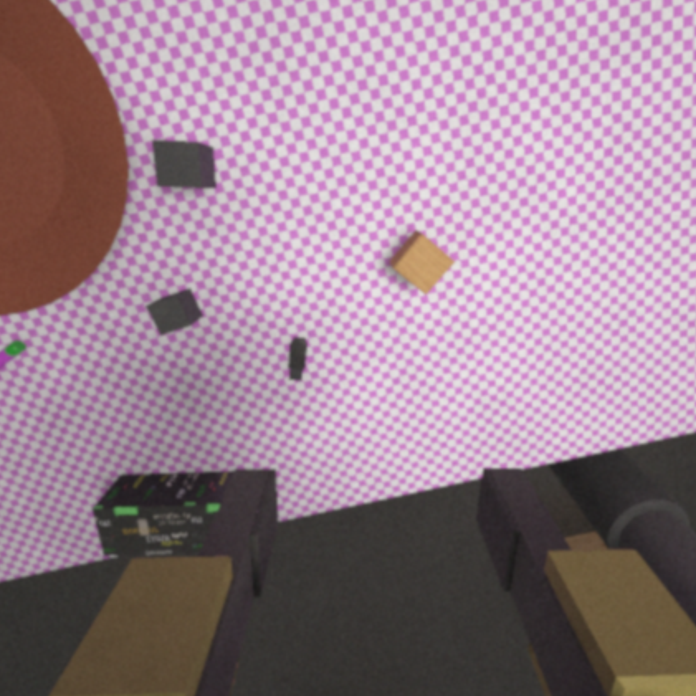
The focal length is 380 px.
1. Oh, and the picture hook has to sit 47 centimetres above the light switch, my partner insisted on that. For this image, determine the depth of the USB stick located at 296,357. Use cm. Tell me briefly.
Around 35.4 centimetres.
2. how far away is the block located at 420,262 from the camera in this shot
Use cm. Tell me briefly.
The camera is 28.9 centimetres from the block located at 420,262.
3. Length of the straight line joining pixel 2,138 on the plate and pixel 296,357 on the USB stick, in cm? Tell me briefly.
About 28.2 centimetres, straight-line.
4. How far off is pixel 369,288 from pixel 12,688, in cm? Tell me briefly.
approx 229 centimetres
